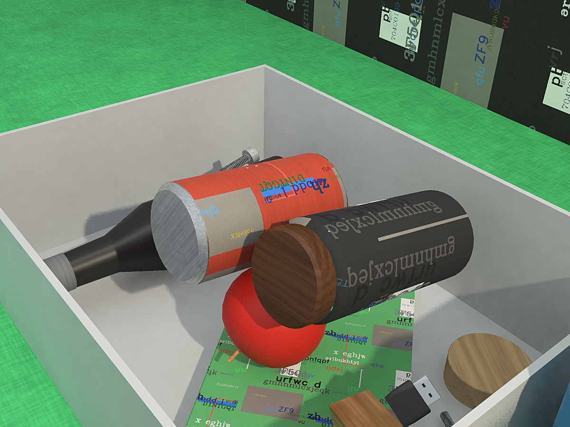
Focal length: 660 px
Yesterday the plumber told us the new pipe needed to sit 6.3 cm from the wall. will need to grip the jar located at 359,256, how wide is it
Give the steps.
Depth ≈ 39.2 cm
Endpoints: (344, 207), (380, 303)
Size in the image = sqrt((380 - 344)^2 + (303 - 207)^2) = 103 px
Physical size = depth * size in the image / focal length = 39.2 * 103 / 660 = 6.1 cm
